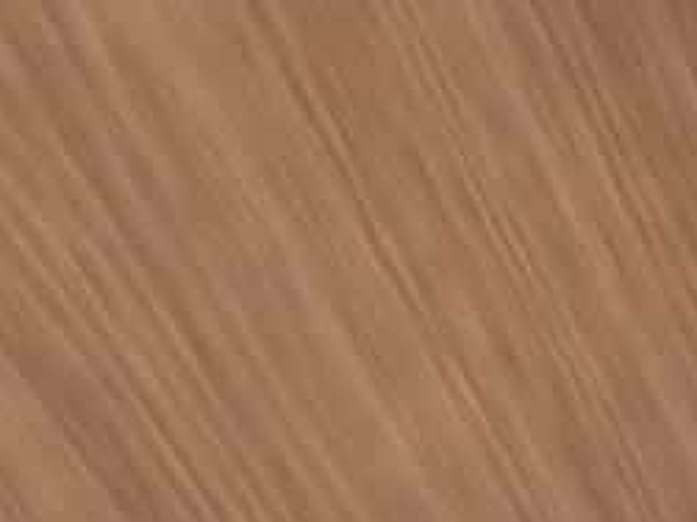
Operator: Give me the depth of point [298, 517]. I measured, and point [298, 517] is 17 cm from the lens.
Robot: 17 cm
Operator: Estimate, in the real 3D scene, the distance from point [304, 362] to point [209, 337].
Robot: 1.3 cm
